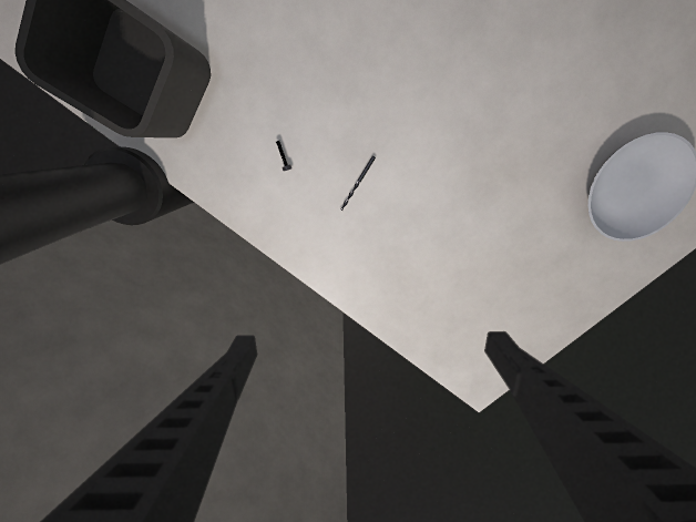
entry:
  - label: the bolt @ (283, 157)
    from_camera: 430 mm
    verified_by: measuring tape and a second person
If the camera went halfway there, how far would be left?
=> 215 mm
